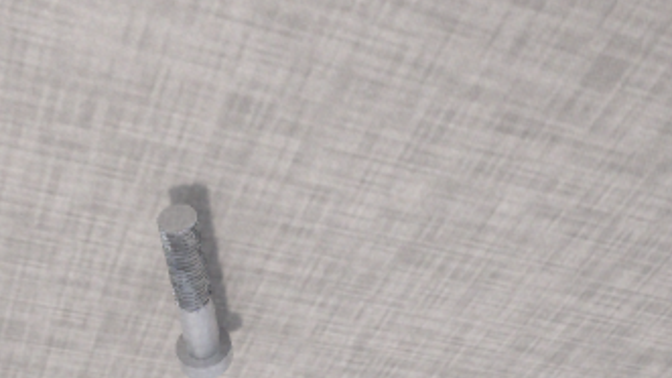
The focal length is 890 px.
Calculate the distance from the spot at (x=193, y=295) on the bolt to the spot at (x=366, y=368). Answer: 5.8 cm
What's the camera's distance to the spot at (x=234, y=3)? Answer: 14.7 cm
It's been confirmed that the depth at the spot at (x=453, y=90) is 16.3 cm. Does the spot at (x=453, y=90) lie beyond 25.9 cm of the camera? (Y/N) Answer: N
